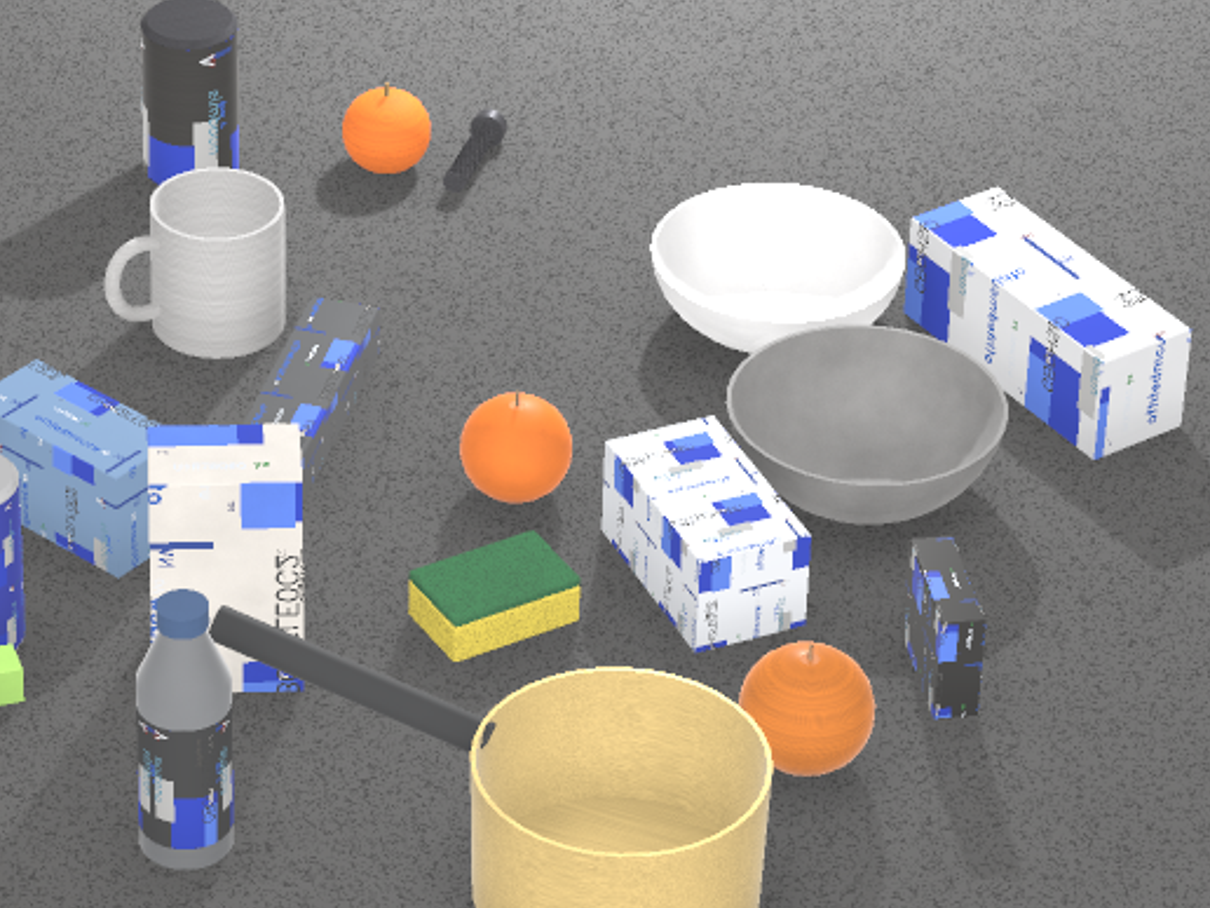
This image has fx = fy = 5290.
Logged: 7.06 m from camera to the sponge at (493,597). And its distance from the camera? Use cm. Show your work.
Depth = 706.0 cm, as given
No estimate is needed, so the answer is 706.0 cm.
